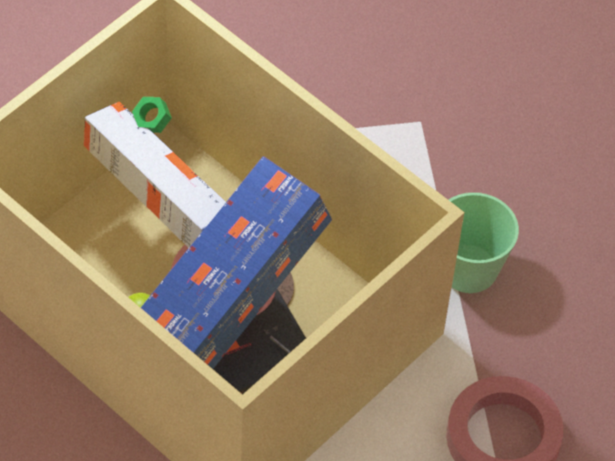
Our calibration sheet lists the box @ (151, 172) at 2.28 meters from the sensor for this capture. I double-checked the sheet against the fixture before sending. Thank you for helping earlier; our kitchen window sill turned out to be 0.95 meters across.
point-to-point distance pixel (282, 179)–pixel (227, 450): 0.26 meters
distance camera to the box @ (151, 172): 2.28 meters
